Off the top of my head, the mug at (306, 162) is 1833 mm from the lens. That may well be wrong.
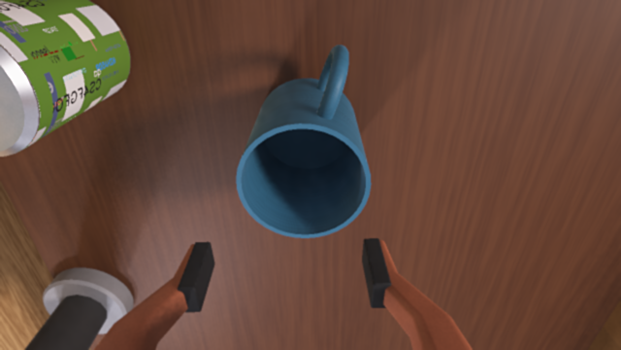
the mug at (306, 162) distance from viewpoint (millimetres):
306
